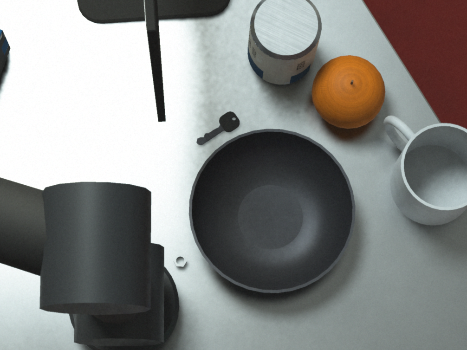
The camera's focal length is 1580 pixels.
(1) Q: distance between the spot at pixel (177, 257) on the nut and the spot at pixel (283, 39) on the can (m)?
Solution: Around 0.26m, point to point.
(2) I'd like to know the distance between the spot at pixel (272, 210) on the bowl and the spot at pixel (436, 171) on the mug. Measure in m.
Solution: Approximately 0.18m.
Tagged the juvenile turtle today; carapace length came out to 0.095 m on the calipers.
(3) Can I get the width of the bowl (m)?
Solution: Just about 0.17m.
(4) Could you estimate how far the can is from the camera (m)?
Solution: Its depth is about 1.62m.
